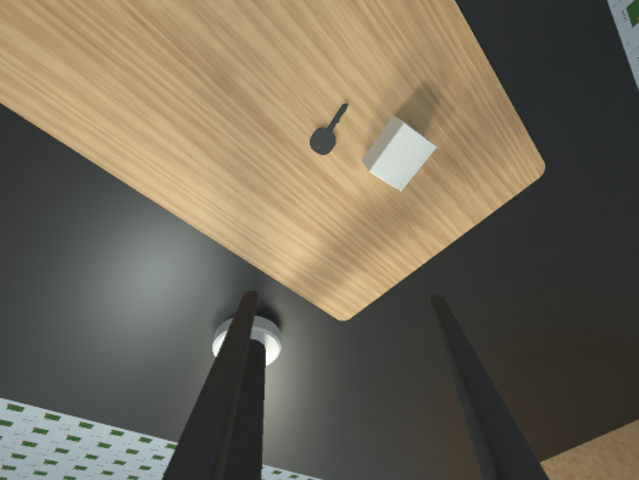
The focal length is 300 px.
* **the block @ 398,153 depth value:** 0.267 m.
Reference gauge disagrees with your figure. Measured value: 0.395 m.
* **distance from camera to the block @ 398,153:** 0.395 m.
